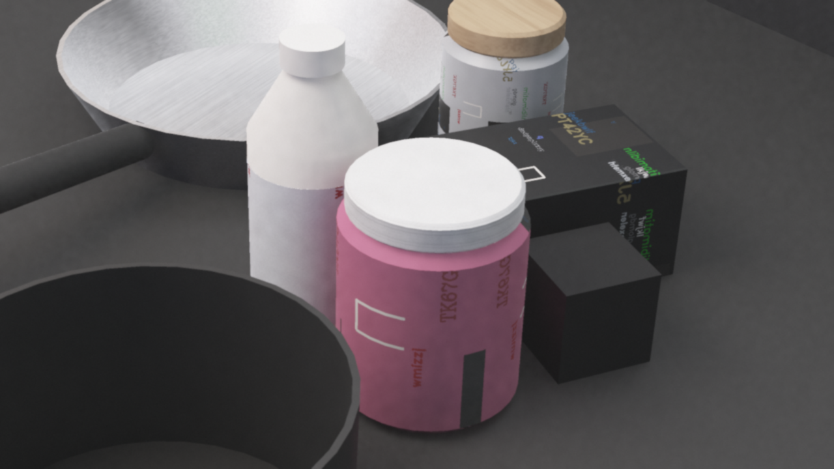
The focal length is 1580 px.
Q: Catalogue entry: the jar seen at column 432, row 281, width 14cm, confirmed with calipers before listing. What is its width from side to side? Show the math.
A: Actual span: about 14.0 cm (from the question)
There's nothing to calculate: the width is 14.0 cm.
